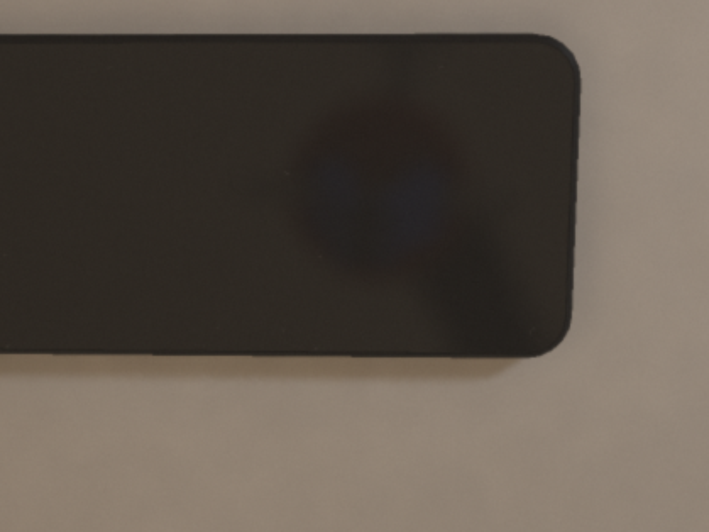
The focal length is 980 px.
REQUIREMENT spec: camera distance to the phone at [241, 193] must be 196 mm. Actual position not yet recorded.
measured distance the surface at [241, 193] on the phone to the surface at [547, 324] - 78 mm
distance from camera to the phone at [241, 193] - 227 mm
